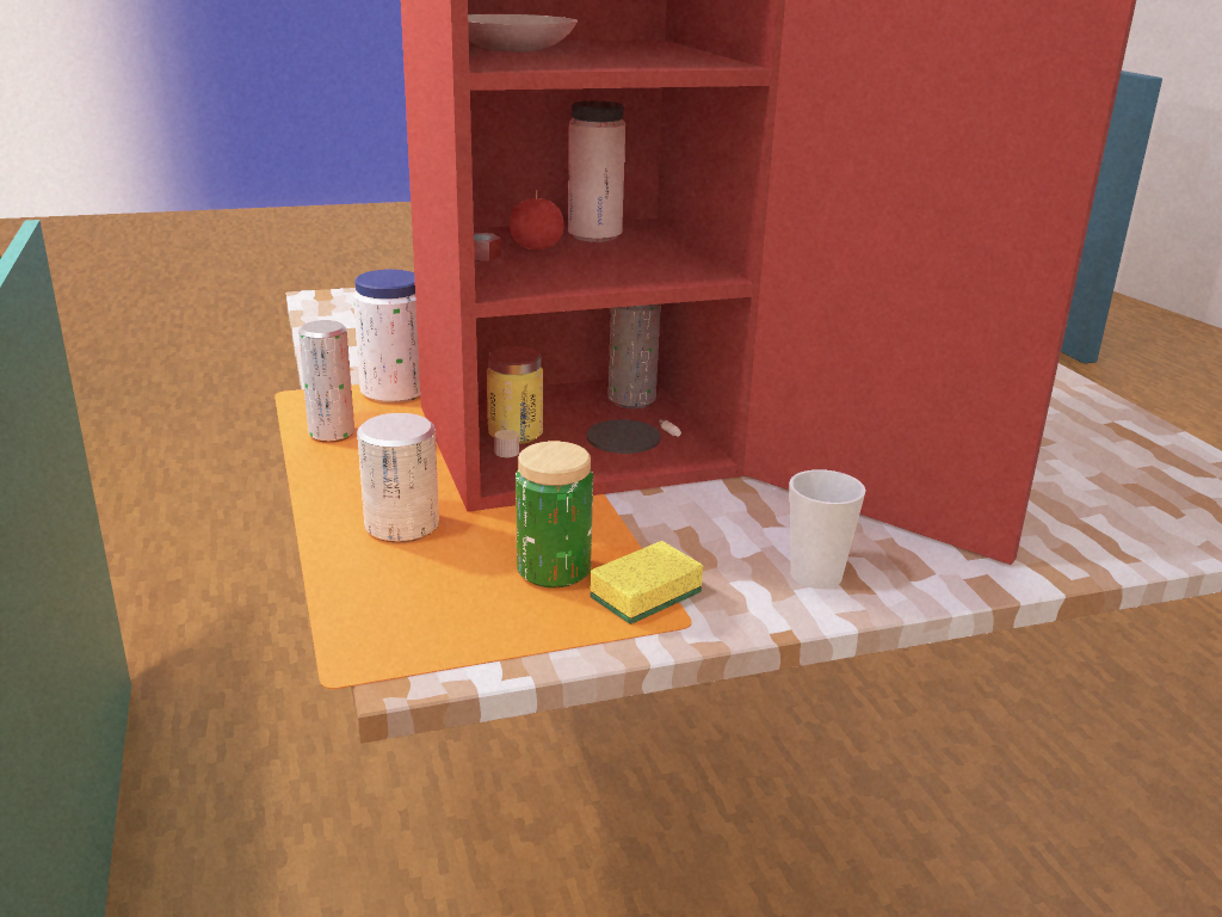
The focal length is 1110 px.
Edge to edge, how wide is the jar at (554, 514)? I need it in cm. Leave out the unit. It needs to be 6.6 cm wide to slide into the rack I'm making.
6.9
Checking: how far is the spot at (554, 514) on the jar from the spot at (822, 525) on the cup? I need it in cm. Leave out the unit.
24.2
